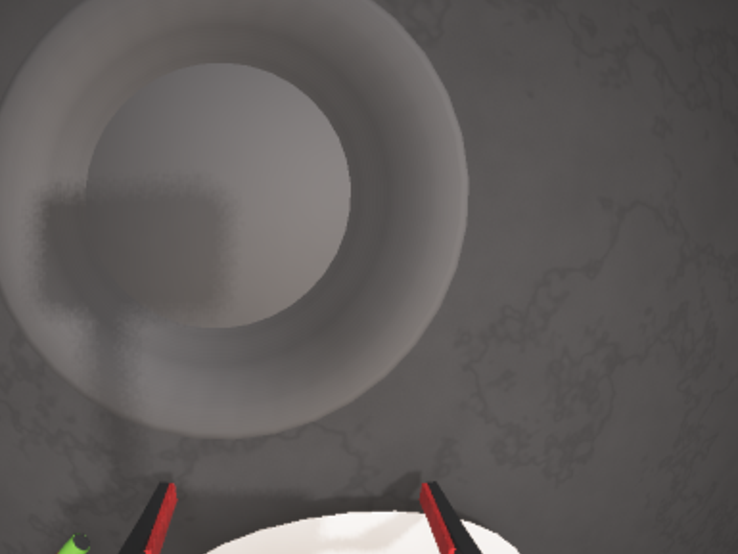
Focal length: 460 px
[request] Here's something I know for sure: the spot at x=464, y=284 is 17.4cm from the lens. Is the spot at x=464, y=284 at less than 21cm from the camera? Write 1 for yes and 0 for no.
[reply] 1
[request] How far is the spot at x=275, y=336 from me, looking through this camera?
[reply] Around 15.7cm
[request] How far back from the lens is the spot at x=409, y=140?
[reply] Around 14.7cm
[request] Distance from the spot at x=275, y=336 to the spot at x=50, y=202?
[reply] Around 9.5cm
